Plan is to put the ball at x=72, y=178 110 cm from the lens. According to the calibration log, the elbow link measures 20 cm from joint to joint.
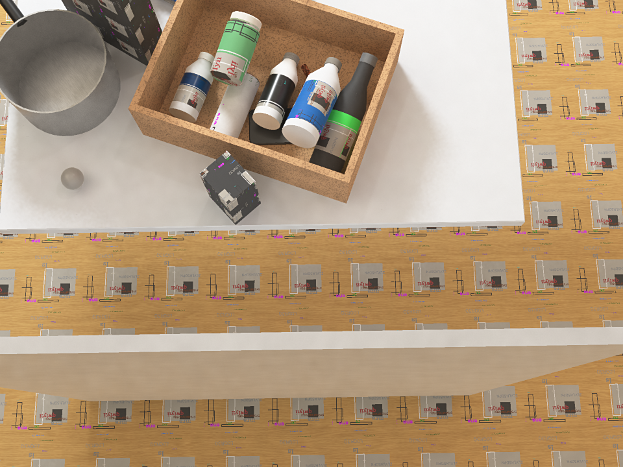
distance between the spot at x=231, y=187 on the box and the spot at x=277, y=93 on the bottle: 22 cm
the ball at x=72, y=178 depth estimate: 142 cm
